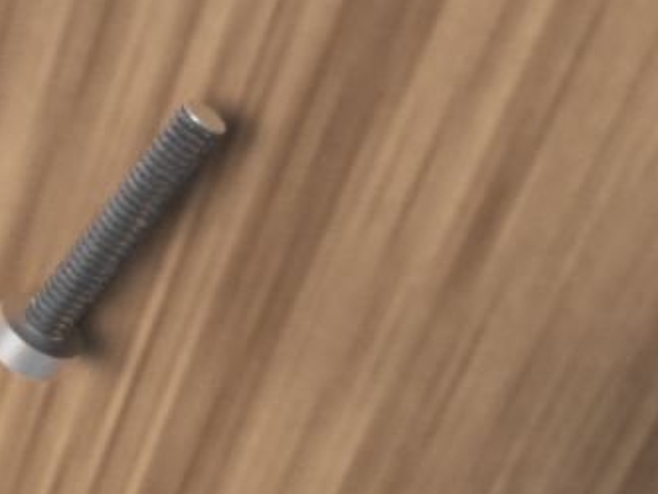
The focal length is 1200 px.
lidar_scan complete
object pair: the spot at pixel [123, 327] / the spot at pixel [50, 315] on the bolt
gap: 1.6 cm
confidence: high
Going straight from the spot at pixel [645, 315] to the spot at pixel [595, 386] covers 1.5 cm.
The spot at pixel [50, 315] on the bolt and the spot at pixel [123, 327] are 1.6 cm apart.
